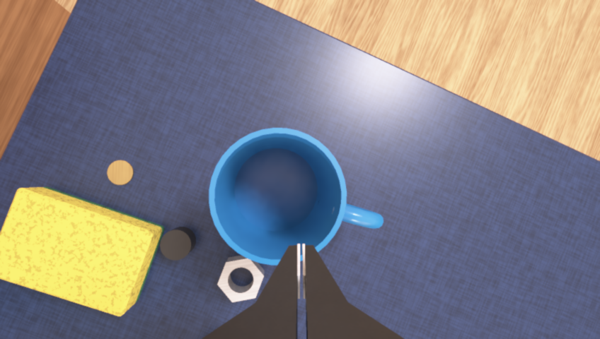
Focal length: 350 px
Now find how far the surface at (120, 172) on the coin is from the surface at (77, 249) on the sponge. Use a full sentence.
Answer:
From the surface at (77, 249) on the sponge to the surface at (120, 172) on the coin it is 0.066 m.
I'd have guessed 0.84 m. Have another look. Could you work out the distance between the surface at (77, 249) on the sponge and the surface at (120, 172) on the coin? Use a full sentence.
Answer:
Taking depth into account, the surface at (77, 249) on the sponge and the surface at (120, 172) on the coin are 0.066 m apart.
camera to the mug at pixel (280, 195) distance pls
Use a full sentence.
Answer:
In camera coordinates, the mug at pixel (280, 195) has a depth of 0.296 m.
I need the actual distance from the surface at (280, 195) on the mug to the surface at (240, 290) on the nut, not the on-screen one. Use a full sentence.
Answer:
The surface at (280, 195) on the mug and the surface at (240, 290) on the nut are 0.084 m apart.
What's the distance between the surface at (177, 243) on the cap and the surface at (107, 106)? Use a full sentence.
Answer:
Taking depth into account, the surface at (177, 243) on the cap and the surface at (107, 106) are 0.127 m apart.
